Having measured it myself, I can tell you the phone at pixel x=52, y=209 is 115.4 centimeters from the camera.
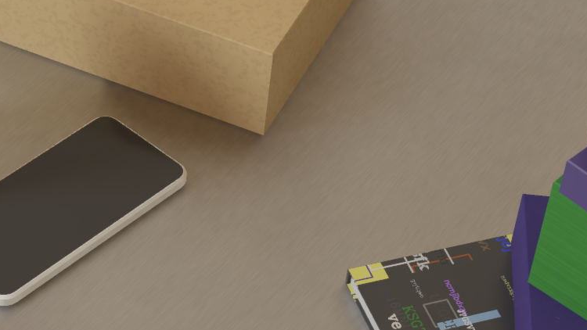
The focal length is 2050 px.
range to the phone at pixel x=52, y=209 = 115.4 centimeters
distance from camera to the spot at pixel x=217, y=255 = 115.2 centimeters
